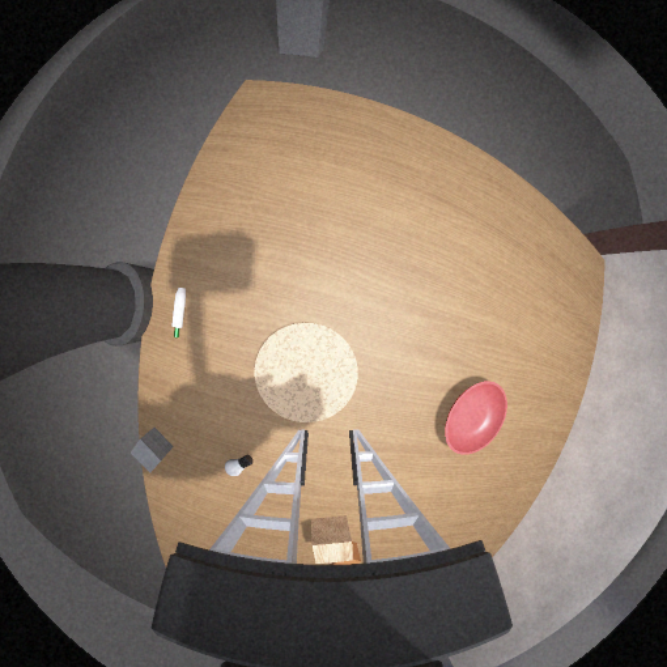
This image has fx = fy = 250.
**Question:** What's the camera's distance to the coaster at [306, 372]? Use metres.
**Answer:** 0.232 meters

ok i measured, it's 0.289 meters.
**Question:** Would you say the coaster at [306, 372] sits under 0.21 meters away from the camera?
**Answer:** no

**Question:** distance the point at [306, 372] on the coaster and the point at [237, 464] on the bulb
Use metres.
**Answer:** 0.157 meters

